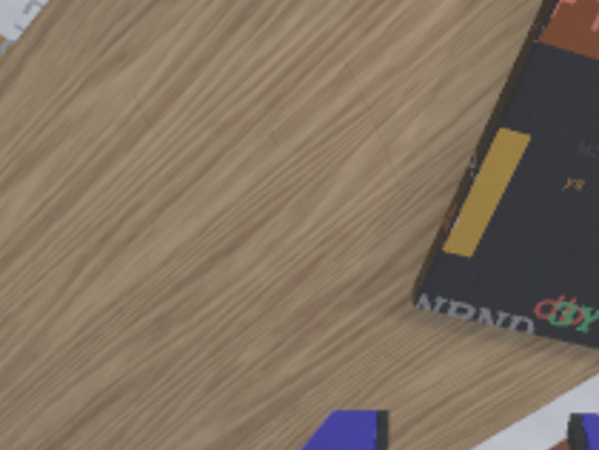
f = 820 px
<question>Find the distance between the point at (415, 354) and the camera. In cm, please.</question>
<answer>29.4</answer>
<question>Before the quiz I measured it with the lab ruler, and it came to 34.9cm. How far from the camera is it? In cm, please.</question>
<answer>34.9</answer>
